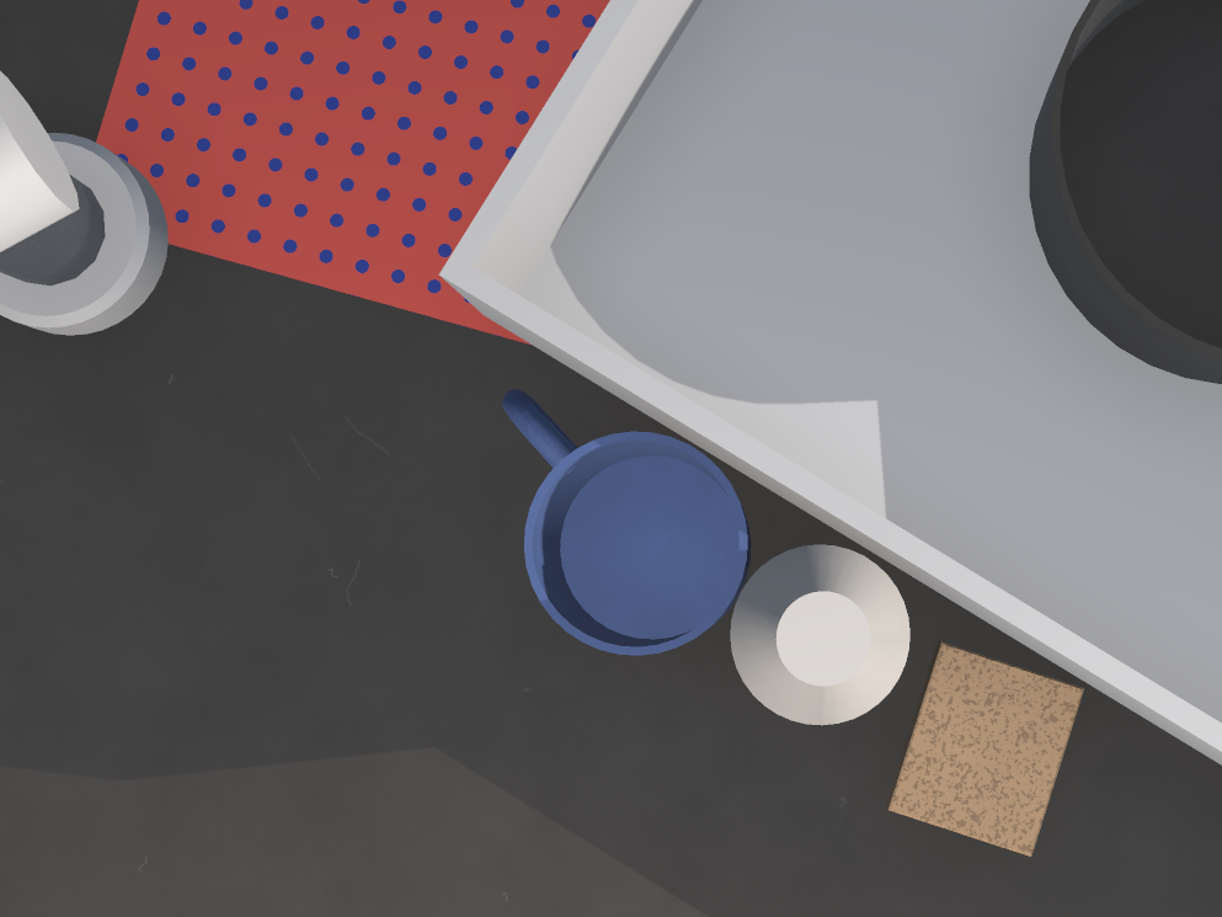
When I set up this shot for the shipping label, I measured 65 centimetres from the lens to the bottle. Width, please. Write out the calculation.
Depth = 65.0 cm (your figure)
Edge pixels: (757, 571), (883, 697)
Size in the image = √((883 - 757)² + (697 - 571)²) = 178 px
Focal length ≈ 2270 px
Actual size = depth × size in the image / focal length = 65.0 × 178 / 2270 = 5.1 cm
